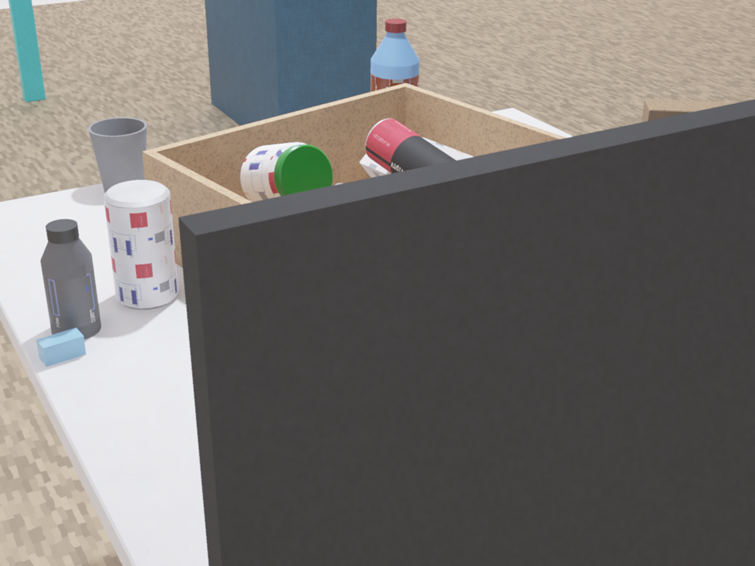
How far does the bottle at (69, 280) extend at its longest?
10.7 centimeters
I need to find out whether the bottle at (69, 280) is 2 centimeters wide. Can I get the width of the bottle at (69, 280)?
4.8 centimeters
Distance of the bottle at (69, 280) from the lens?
100.6 centimeters
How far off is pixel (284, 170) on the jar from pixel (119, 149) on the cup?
30.1 centimeters
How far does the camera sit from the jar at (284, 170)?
111.7 centimeters
